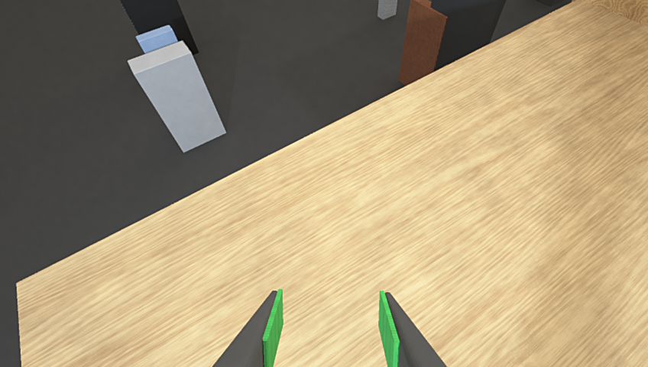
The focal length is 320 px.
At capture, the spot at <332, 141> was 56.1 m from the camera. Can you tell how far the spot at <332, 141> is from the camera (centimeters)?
56.1 m can't be right. It looks like about 56.1 centimetres.
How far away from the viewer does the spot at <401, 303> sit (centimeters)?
39.8 centimetres
